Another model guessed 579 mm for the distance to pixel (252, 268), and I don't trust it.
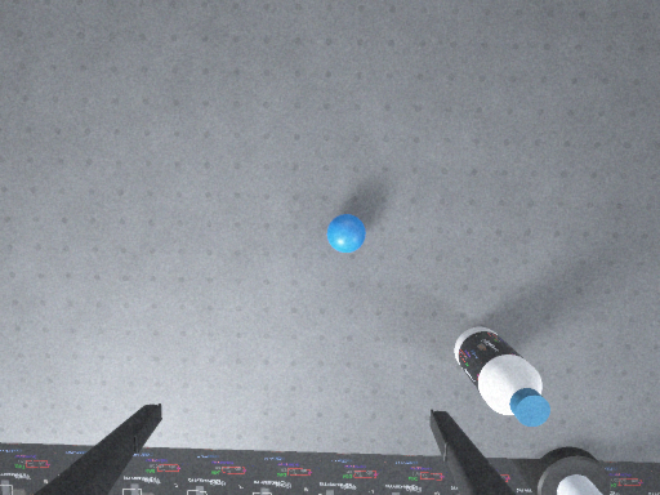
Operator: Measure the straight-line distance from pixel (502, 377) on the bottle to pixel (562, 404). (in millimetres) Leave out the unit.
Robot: 182
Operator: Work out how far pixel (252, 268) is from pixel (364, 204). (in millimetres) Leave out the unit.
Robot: 151
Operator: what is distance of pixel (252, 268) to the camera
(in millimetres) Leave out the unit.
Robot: 464
